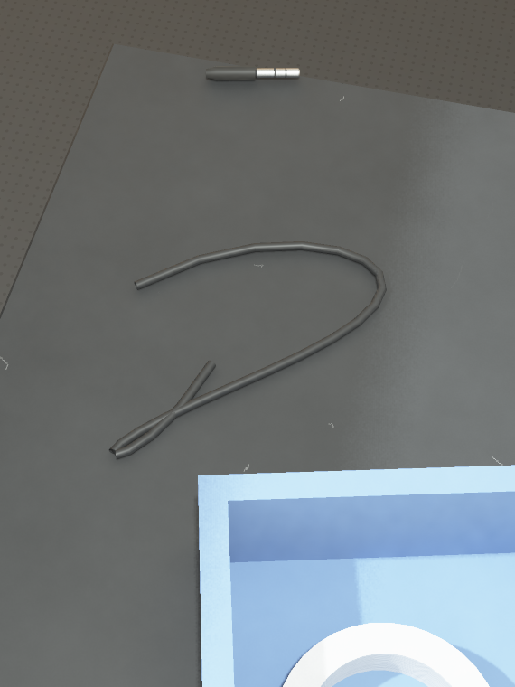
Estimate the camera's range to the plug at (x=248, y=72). 83.7 cm.
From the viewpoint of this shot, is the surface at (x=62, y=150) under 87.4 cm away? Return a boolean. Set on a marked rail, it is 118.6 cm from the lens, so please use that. False.
